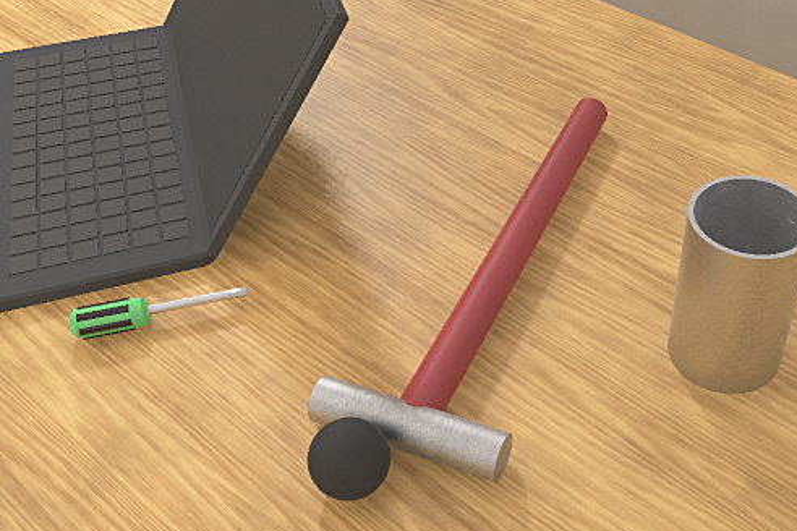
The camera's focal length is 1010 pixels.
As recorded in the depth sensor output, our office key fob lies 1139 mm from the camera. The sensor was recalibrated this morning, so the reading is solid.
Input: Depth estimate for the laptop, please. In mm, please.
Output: 766 mm.
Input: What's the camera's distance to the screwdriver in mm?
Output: 606 mm.
